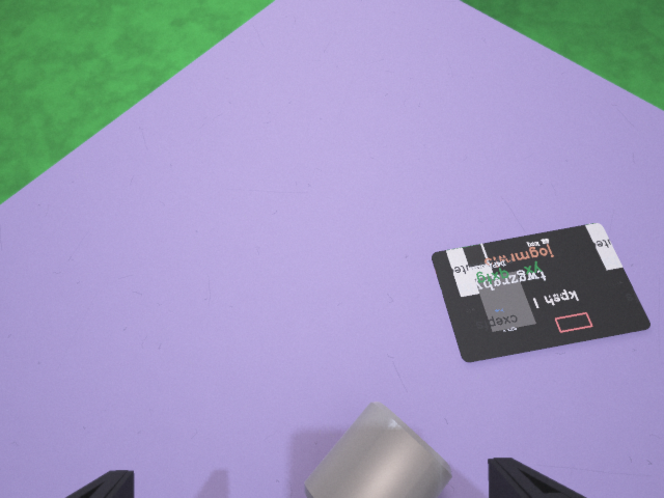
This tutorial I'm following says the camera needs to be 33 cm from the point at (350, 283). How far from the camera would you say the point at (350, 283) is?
20.8 cm
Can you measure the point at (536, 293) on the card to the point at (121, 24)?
173.7 cm
